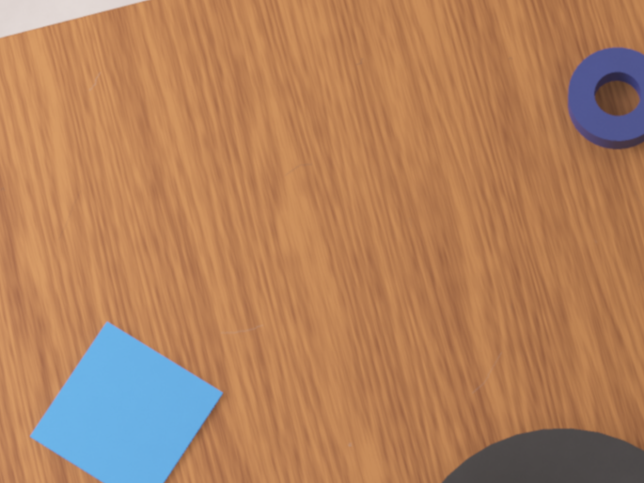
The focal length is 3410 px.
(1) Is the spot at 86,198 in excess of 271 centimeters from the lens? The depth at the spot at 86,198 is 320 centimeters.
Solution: yes
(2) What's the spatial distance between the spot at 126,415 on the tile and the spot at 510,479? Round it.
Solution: 36 centimeters
